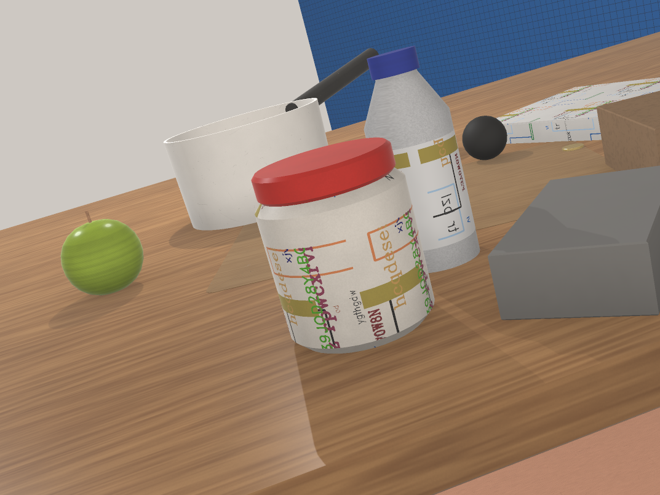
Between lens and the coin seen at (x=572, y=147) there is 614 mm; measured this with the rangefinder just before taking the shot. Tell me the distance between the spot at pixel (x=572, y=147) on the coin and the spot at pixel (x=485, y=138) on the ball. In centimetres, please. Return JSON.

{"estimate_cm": 7.1}

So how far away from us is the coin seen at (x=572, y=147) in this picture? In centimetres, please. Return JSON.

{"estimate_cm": 61.4}

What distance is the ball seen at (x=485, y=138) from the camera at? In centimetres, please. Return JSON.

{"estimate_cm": 64}

